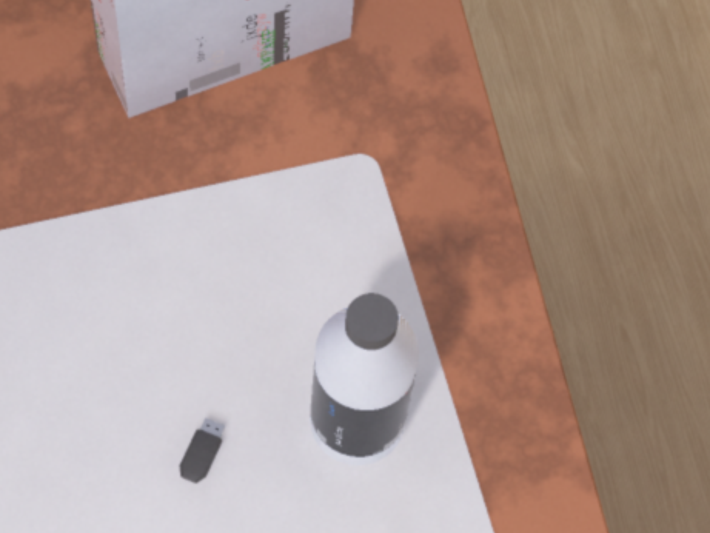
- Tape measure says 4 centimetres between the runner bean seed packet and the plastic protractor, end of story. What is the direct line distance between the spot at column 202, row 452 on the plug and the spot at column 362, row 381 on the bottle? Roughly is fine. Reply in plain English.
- The distance from the spot at column 202, row 452 on the plug to the spot at column 362, row 381 on the bottle is 15 centimetres.
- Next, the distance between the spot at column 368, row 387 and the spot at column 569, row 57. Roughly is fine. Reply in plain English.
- Measured in 3D, the distance from the spot at column 368, row 387 to the spot at column 569, row 57 is 125 centimetres.
